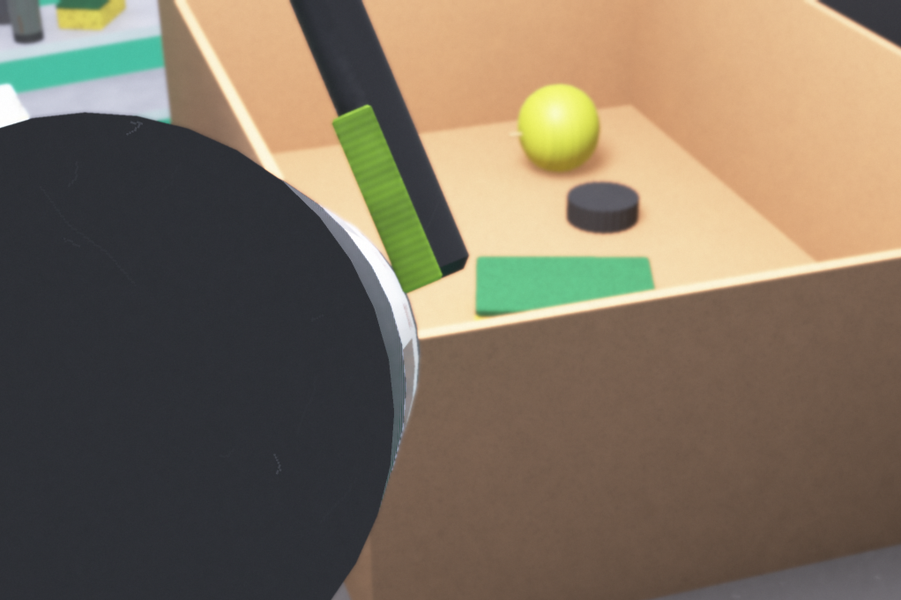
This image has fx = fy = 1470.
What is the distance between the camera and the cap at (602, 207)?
105.2 cm

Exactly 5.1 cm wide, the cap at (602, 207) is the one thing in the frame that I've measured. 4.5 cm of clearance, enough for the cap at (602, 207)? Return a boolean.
False

